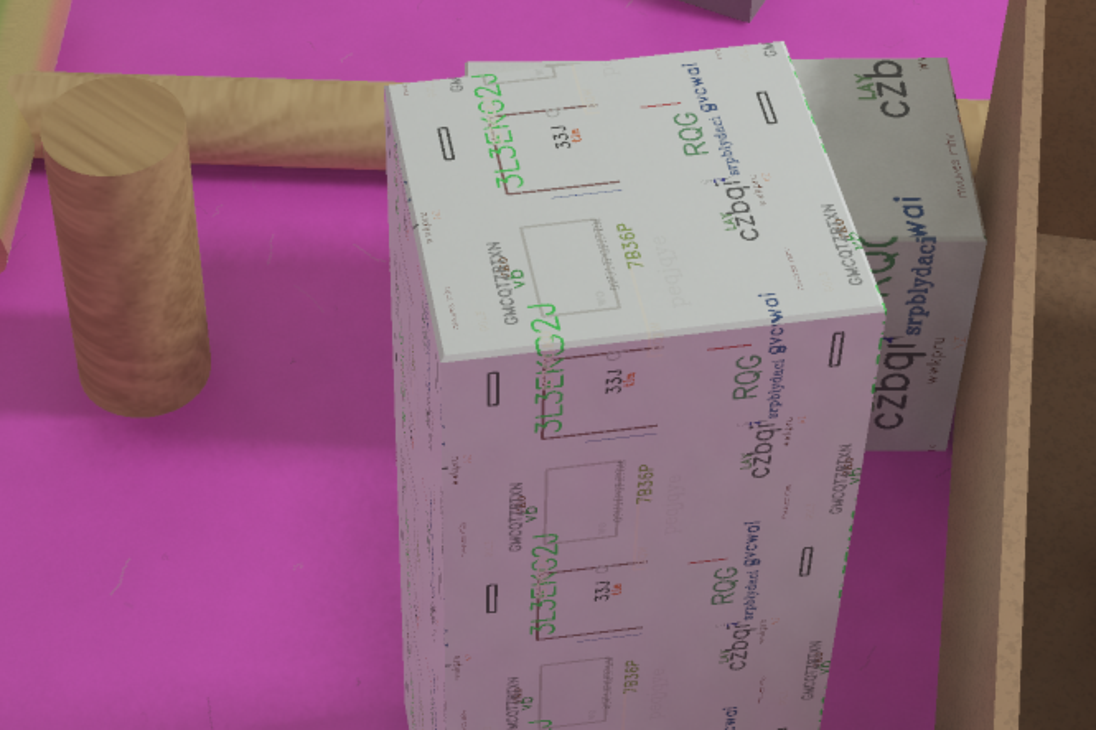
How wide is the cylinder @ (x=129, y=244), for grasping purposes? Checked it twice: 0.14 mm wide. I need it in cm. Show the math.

0.14 mm can't be right, so I'll go by the picture.
Distance ~ 63.2 cm
Opposite edges: (60, 258), (196, 236)
Apparent span = sqrt((196 - 60)**2 + (258 - 236)**2) = 138 px
Focal length ~ 2570 px
True span = distance * apparent span / focal length = 63.2 * 138 / 2570 = 3.4 cm
